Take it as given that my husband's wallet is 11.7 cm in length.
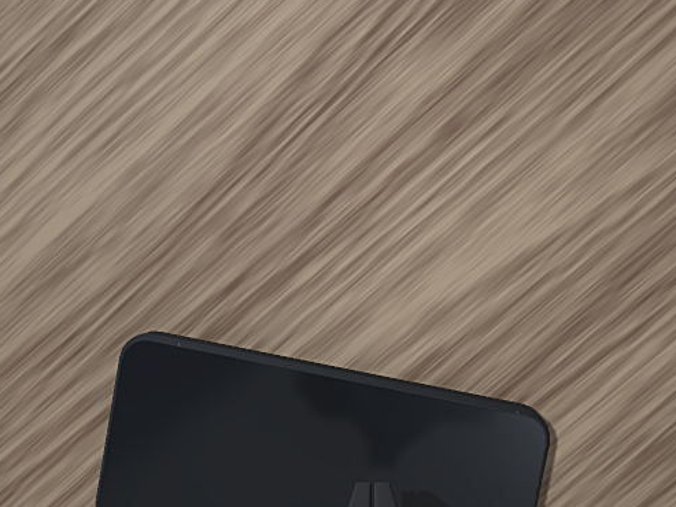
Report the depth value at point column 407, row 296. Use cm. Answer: About 16.5 cm.
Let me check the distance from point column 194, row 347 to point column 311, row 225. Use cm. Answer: About 5.7 cm.
